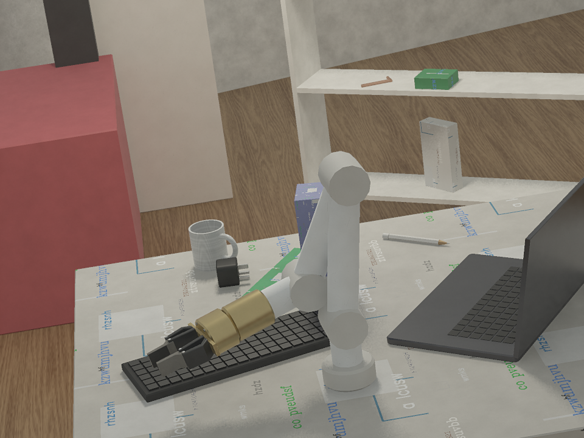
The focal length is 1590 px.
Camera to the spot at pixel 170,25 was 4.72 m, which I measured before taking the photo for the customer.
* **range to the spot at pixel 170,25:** 4.72 m
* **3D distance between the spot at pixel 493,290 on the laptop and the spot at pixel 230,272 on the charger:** 0.47 m
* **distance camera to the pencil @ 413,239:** 2.91 m
